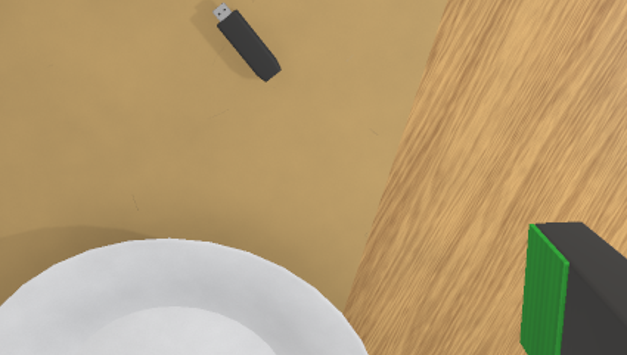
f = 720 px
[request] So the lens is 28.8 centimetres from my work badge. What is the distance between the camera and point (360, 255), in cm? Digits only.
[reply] 43.8
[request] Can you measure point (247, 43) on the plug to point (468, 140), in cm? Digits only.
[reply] 14
